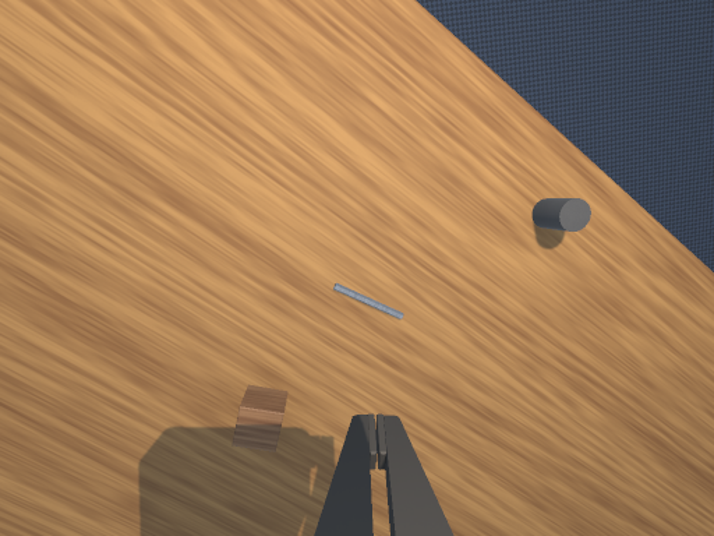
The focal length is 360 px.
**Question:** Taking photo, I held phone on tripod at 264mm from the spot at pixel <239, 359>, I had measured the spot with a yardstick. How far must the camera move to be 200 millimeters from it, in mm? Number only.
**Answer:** 64

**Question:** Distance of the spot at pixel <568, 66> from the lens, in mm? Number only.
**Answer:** 1121

